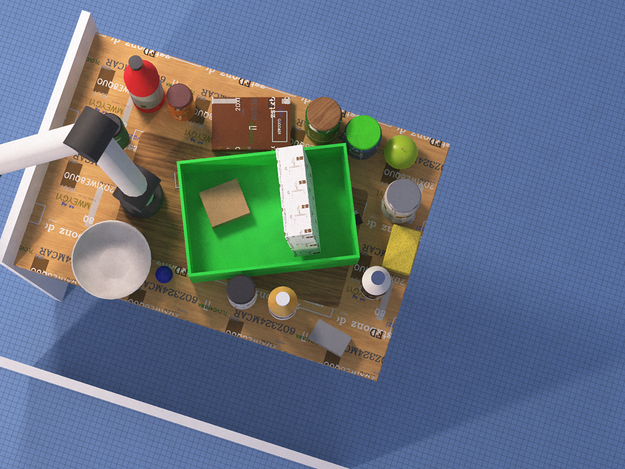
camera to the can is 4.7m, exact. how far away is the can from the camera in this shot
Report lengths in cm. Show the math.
Distance: about 470.0 cm (as stated)
No estimate is needed, so the answer is 470.0 cm.
